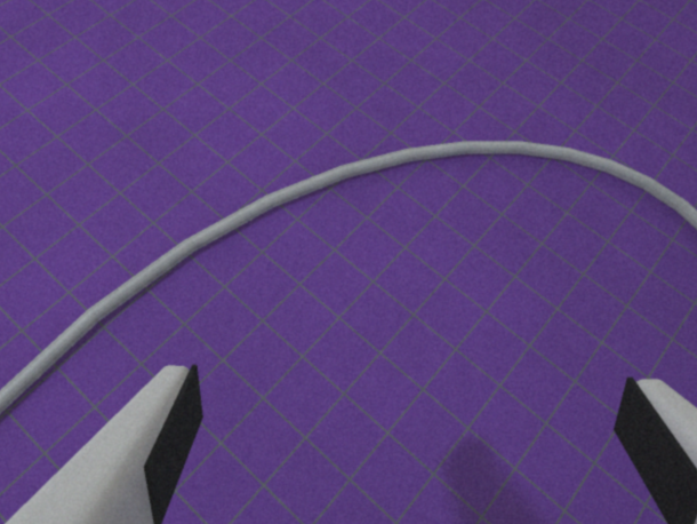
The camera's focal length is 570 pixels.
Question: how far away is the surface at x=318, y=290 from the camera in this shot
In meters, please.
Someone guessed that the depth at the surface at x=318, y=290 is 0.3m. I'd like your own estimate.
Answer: Its depth is about 0.228m.

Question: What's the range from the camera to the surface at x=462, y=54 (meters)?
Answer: Around 0.288m.

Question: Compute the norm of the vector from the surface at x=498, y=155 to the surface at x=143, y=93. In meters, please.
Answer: Close to 0.167m.

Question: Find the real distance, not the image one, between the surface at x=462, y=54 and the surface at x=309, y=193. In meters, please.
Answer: roughly 0.114m

